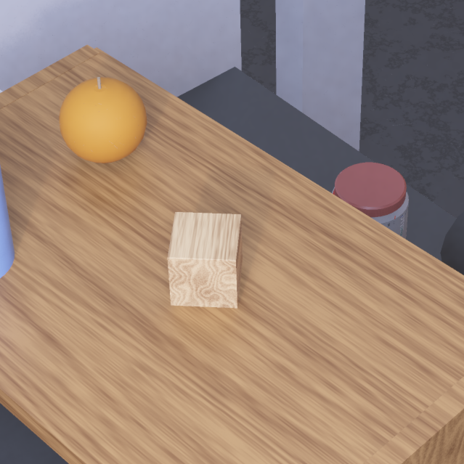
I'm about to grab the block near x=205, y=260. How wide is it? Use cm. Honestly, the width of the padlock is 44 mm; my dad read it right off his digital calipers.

5.2 centimetres

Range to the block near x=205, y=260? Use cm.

102.2 centimetres

